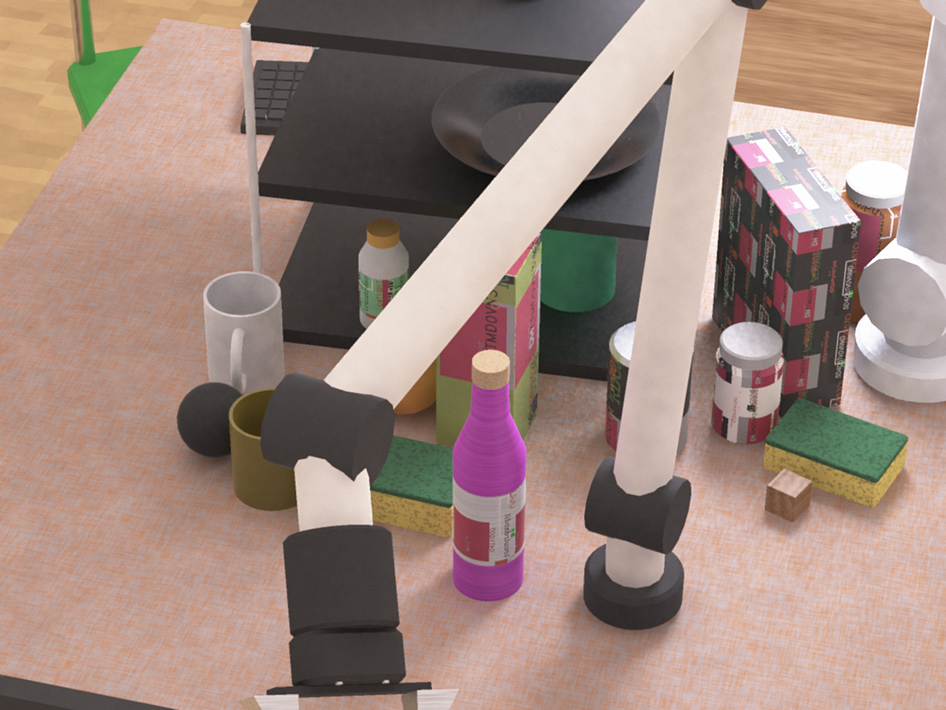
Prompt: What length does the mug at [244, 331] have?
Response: About 0.11 m

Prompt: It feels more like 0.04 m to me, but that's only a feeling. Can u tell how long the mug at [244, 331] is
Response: About 0.11 m

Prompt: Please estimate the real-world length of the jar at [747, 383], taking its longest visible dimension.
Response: About 0.11 m

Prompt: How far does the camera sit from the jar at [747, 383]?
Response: About 2.4 m

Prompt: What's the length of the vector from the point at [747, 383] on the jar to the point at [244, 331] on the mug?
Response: About 0.45 m

